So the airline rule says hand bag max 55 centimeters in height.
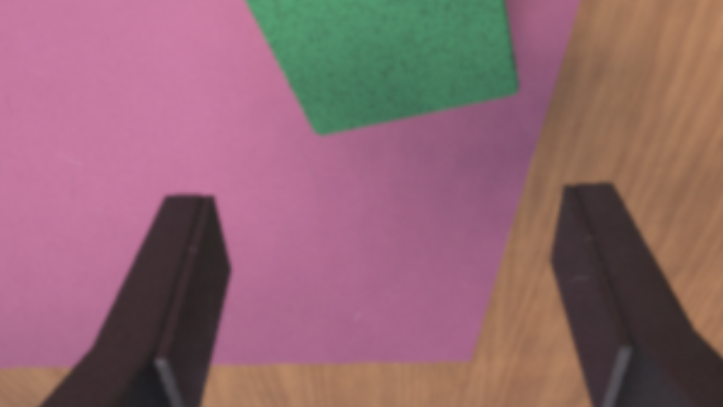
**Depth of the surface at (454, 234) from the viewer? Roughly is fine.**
30 centimeters.

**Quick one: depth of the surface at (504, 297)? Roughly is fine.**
34 centimeters.

